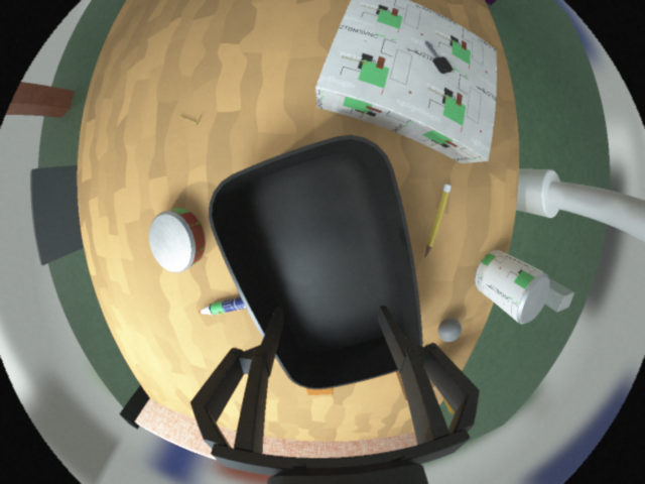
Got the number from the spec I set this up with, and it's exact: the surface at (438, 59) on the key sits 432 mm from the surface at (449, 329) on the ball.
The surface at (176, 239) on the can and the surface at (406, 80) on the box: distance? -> 388 mm.
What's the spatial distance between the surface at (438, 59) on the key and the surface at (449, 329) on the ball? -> 432 mm.
